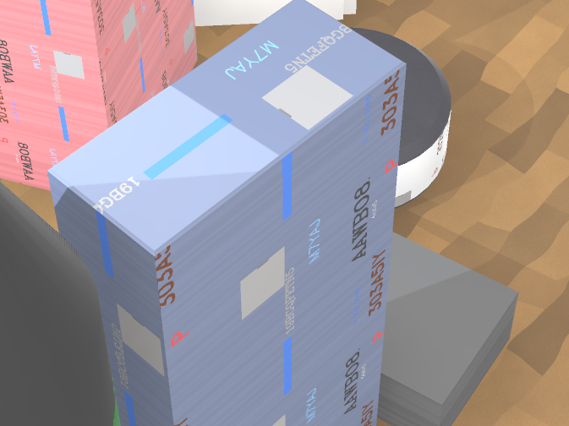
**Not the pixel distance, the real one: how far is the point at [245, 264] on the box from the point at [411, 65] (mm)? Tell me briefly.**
My estimate is 249mm.

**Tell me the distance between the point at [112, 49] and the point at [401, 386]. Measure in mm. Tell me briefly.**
Around 167mm, point to point.

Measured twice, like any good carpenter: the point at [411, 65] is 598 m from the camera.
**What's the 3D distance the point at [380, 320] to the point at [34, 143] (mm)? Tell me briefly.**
I'd say 189mm.

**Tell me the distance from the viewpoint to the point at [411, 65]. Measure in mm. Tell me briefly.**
598 m can't be right. It looks like about 598mm.

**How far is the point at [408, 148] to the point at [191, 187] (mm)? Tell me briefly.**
Close to 235mm.

